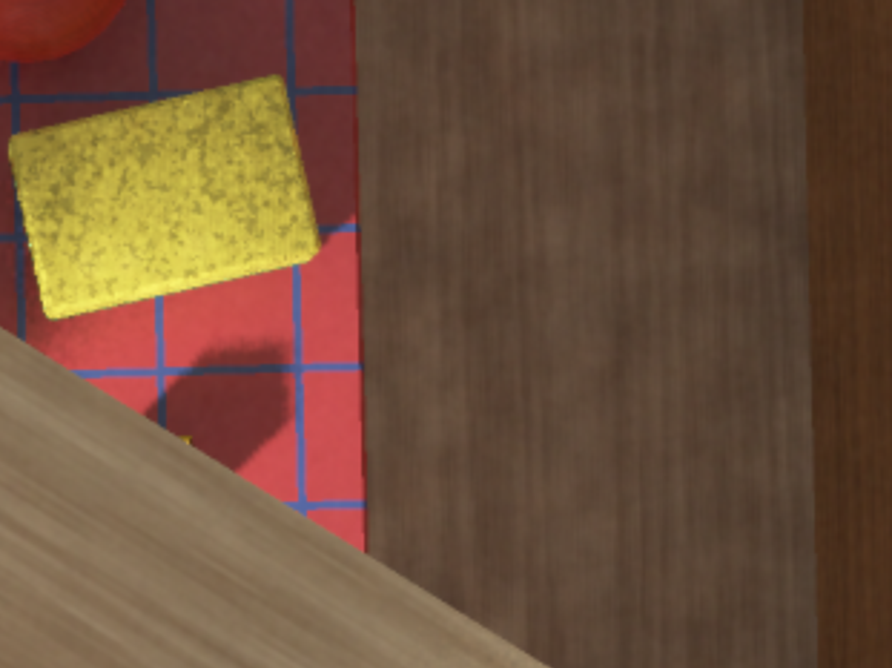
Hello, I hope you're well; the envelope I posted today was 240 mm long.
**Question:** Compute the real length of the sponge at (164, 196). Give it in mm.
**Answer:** 96 mm

